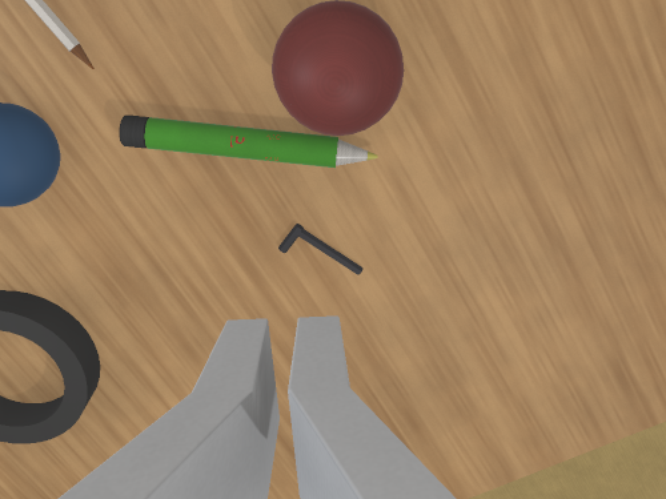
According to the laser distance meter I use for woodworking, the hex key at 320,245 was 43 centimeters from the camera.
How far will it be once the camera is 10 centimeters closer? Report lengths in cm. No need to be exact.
33 centimeters
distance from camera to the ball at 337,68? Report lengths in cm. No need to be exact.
32 centimeters
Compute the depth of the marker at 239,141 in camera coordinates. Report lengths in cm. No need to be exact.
39 centimeters
